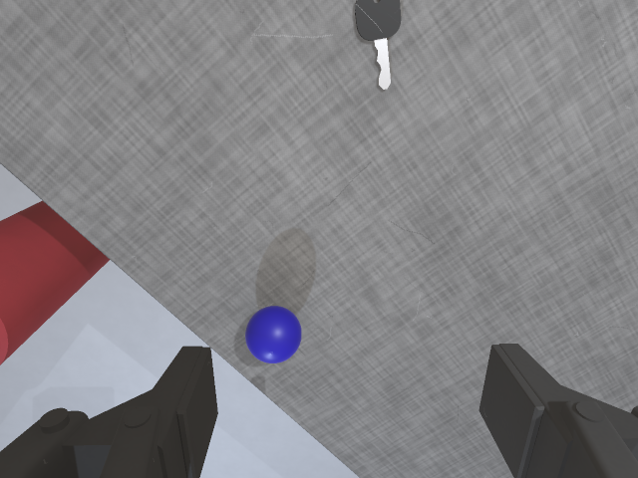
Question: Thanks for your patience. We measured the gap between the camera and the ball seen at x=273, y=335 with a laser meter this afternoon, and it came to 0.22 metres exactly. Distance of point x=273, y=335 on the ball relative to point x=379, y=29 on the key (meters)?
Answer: 0.17 metres

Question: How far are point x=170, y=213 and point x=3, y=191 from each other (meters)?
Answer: 0.86 metres

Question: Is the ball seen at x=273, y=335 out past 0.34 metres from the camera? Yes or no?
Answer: no

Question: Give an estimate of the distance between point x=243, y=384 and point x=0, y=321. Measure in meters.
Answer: 0.91 metres

